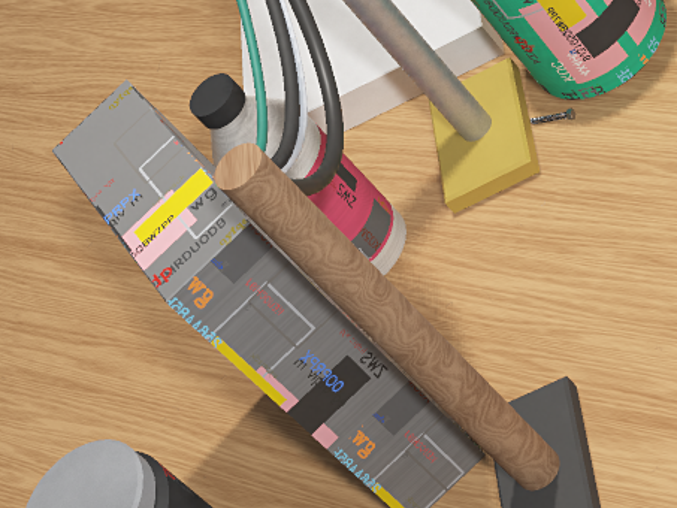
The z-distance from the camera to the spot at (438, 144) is 139.8 centimetres.
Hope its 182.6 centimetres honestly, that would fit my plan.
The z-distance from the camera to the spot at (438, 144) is 139.8 centimetres.
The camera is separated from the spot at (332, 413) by 119.3 centimetres.
